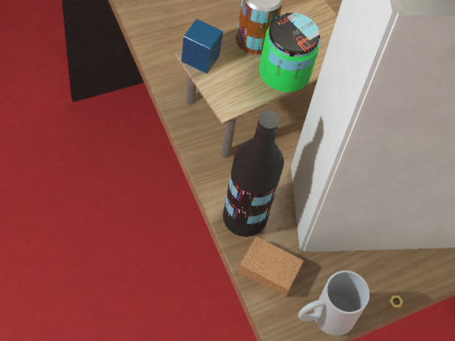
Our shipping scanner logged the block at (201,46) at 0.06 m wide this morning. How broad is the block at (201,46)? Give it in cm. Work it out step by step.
Physical size = 6.0 cm (as stated)
There's nothing to calculate: the width is 6.0 cm.
